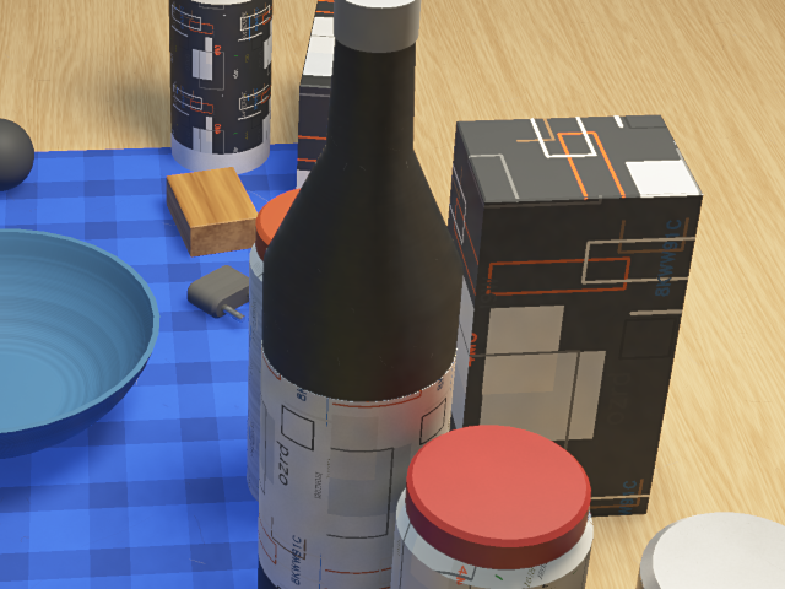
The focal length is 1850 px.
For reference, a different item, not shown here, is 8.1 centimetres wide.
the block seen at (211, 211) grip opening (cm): 4.5
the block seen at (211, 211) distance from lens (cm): 103.5
